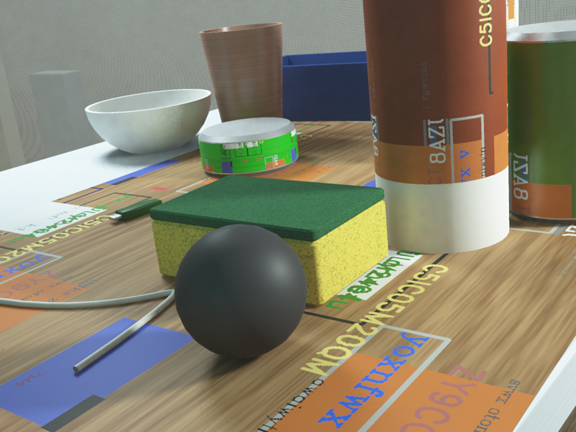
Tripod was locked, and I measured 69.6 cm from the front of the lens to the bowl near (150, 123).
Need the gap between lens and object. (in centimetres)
69.6 cm
